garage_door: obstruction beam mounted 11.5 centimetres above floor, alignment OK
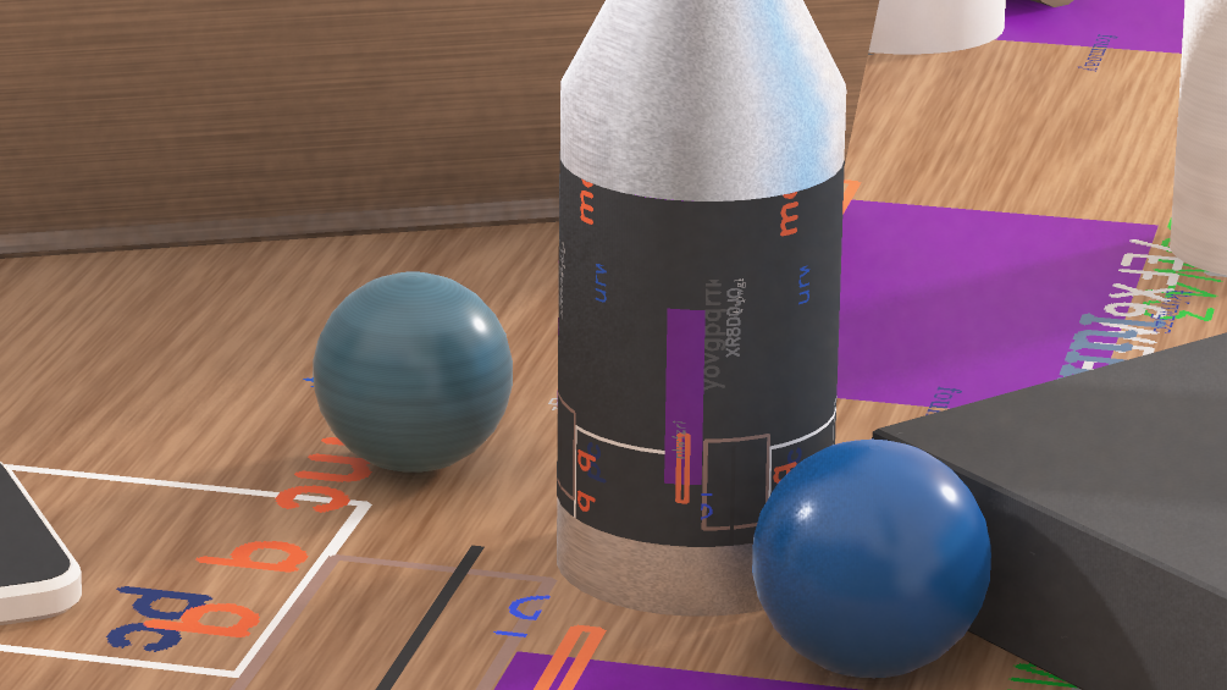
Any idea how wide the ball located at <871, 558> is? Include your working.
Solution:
Distance from the camera ≈ 82.3 cm
Opposite edges: (752, 558), (990, 558)
Apparent size = 990 - 752 = 238 px
Focal length ≈ 4350 px
Real size = distance from the camera · apparent size / focal length = 82.3 · 238 / 4350 = 4.5 cm
